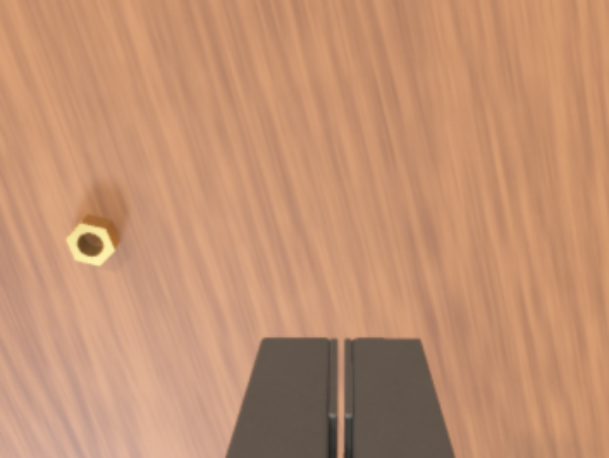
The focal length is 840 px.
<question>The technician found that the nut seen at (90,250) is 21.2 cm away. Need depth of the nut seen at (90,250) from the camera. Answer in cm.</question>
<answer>21.2 cm</answer>
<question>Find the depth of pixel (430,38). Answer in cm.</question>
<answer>18.4 cm</answer>
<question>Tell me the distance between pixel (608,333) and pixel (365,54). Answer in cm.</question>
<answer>9.7 cm</answer>
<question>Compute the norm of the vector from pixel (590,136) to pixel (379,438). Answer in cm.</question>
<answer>13.5 cm</answer>
